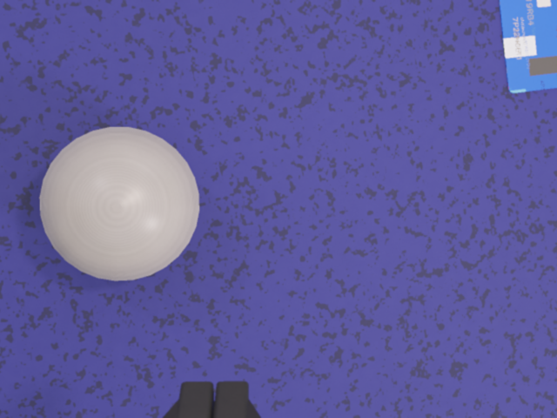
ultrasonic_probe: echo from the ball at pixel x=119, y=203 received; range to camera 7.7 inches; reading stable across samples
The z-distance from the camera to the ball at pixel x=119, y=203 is 7.7 inches.
